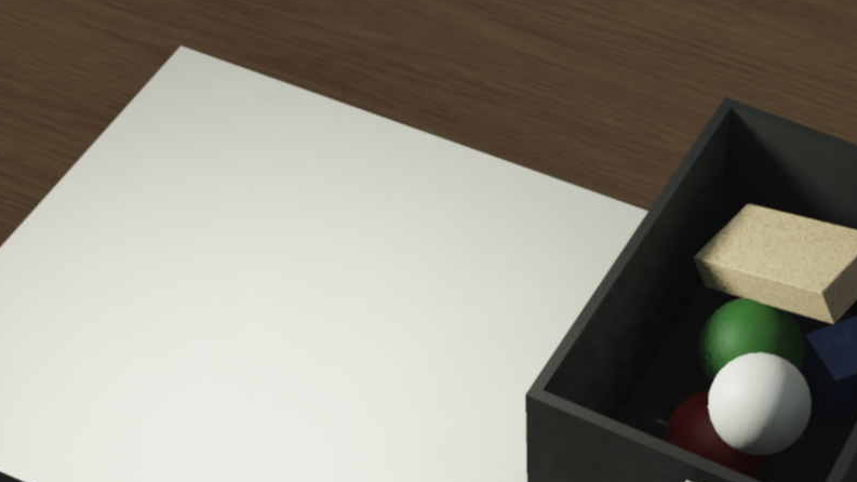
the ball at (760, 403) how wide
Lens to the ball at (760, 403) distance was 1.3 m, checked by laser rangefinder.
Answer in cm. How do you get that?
Depth = 130.0 cm (as stated)
Edges: (709, 404), (809, 404)
Size in pixels = 809 − 709 = 100 px
Focal length ≈ 1920 px
Real size = depth × size in pixels ÷ focal length = 130.0 × 100 ÷ 1920 = 6.8 cm
